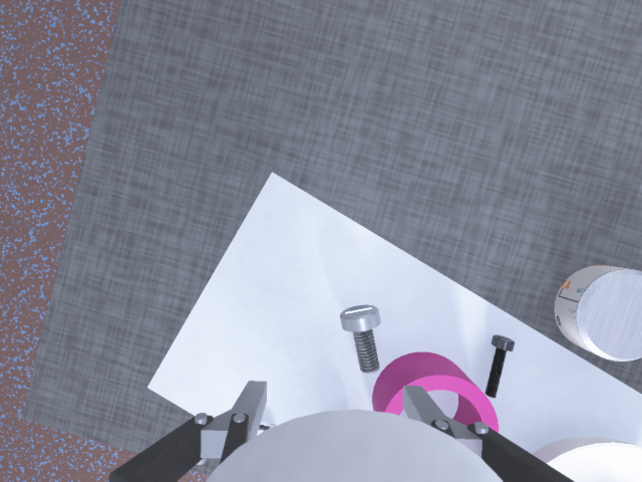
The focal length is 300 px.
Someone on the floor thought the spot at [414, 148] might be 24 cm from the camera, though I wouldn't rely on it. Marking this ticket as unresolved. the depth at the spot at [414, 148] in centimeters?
around 30.5 cm
